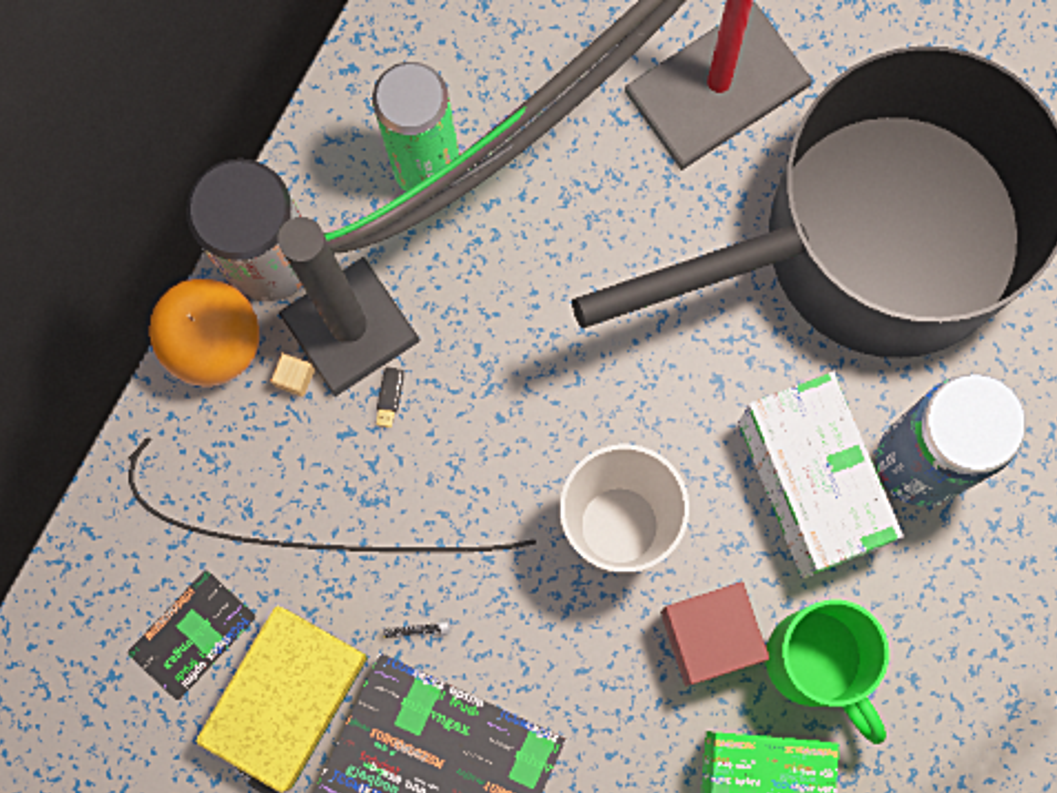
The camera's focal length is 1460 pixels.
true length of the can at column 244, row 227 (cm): 11.4
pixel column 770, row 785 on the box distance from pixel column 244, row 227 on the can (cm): 53.1
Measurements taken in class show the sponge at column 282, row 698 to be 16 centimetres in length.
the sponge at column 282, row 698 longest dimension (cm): 16
